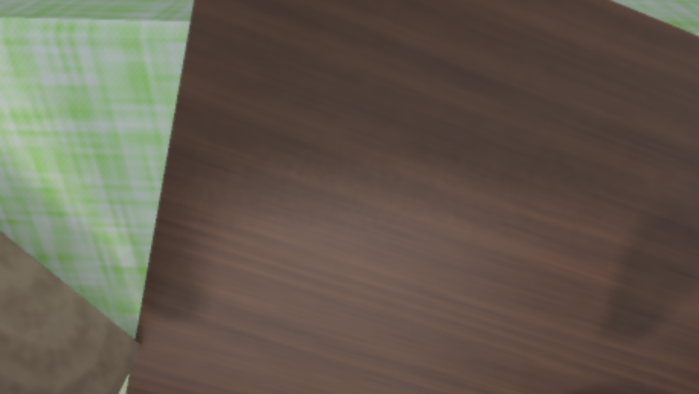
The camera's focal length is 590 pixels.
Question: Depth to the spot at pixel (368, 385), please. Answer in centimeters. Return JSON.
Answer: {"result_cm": 12.4}

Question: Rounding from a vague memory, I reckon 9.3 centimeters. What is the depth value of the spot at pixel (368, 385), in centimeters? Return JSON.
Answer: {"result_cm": 12.4}

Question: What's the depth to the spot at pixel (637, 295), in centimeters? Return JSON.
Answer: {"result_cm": 10.5}

